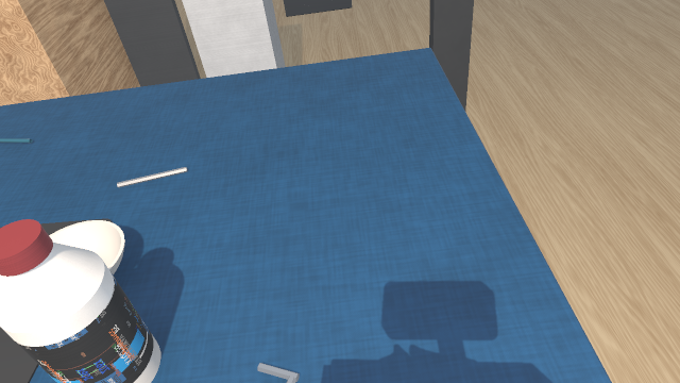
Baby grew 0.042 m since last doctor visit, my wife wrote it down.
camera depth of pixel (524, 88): 2.148 m.
